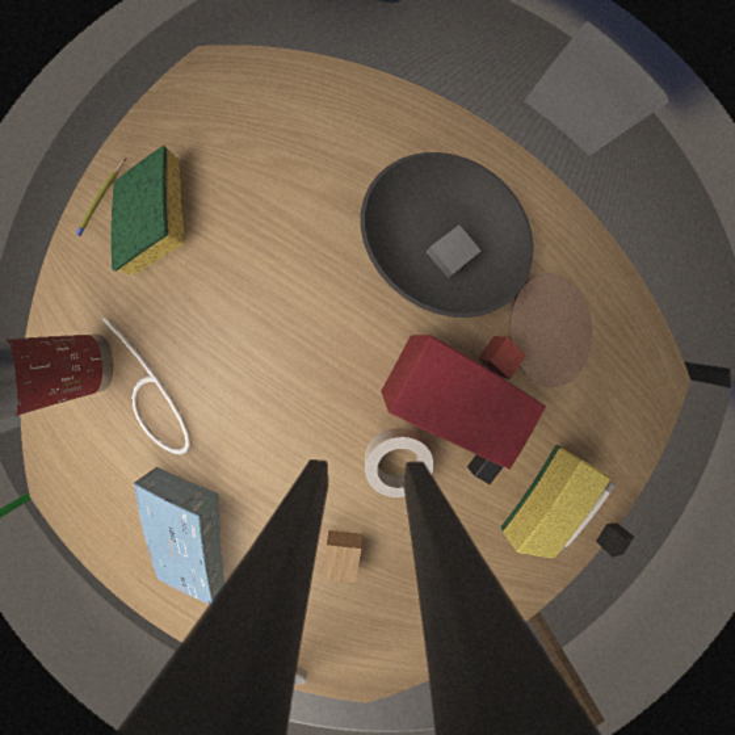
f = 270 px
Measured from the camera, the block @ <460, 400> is 5 inches away.
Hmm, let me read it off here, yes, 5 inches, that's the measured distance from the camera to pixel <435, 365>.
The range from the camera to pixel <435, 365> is 5 inches.
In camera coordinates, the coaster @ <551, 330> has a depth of 7 inches.
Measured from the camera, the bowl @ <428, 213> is 7 inches away.
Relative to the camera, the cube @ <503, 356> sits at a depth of 6 inches.
